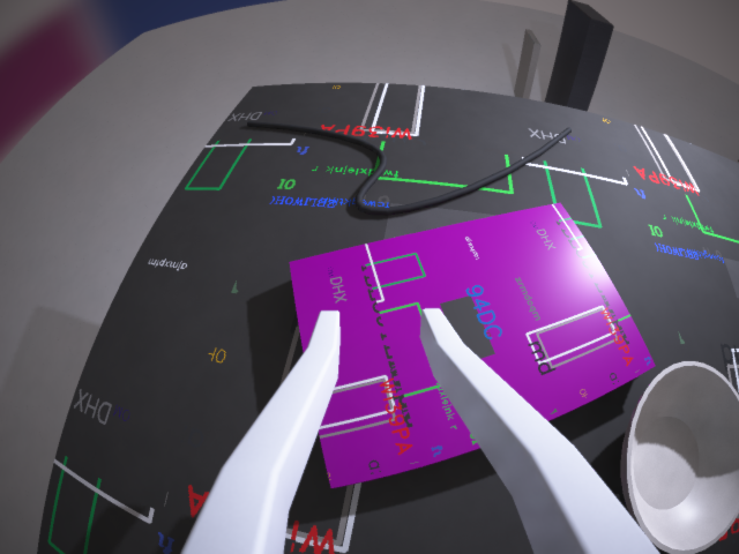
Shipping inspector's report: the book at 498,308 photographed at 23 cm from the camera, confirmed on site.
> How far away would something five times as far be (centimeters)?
115 cm
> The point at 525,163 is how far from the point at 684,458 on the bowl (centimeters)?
31.3 cm
